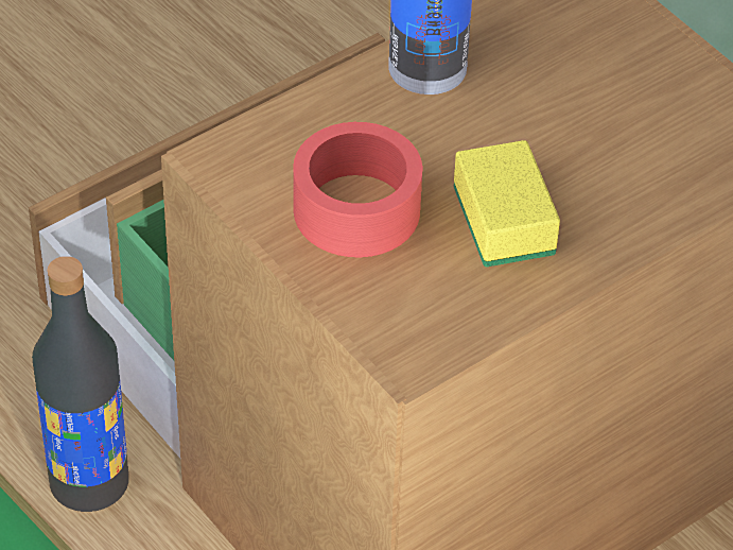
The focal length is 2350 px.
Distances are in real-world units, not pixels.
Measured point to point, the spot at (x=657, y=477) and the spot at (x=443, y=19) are 1.6 ft apart.
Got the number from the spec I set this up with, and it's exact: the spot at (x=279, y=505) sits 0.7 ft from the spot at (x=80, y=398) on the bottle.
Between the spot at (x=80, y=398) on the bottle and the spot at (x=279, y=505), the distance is 0.7 ft.
